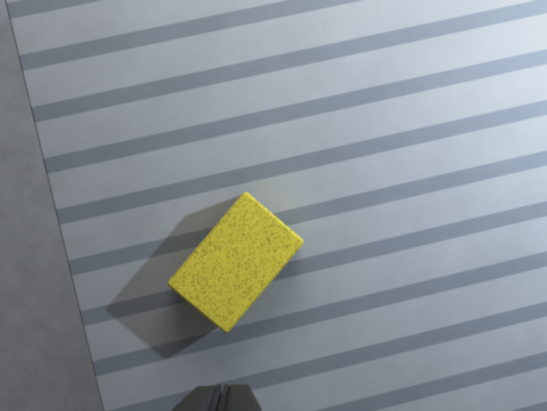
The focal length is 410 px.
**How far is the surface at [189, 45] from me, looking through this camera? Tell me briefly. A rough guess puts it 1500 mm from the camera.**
The depth is 403 mm.

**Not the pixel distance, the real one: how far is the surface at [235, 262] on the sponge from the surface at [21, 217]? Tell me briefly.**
946 mm or so.

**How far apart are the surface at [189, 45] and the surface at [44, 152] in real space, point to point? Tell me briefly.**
My estimate is 175 mm.

